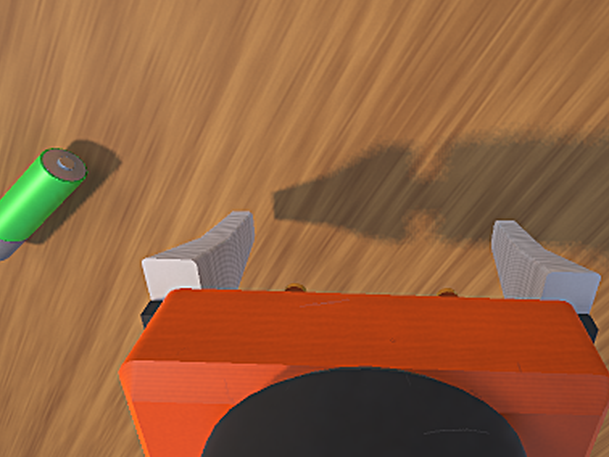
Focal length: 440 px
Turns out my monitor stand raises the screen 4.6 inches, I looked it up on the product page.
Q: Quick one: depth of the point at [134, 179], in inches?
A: around 6.5 inches
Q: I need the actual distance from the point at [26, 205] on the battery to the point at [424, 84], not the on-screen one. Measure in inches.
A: around 5.3 inches
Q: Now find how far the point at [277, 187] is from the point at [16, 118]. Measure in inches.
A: around 3.5 inches
